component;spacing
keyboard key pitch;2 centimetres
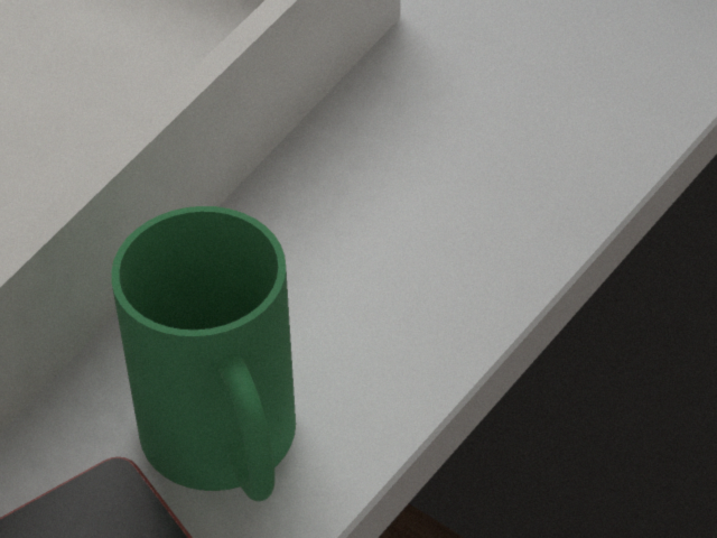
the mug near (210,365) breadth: 6.4 centimetres.
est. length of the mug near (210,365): 11.8 centimetres.
